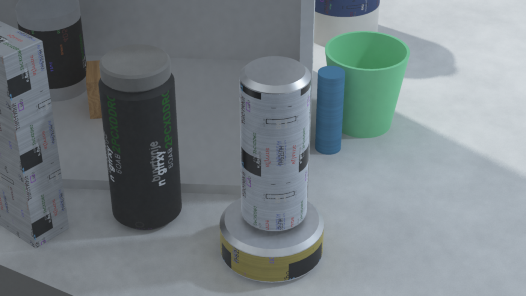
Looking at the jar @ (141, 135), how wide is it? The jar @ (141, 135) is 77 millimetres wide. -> 77 millimetres
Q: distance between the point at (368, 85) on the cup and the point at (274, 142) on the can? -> 280 millimetres
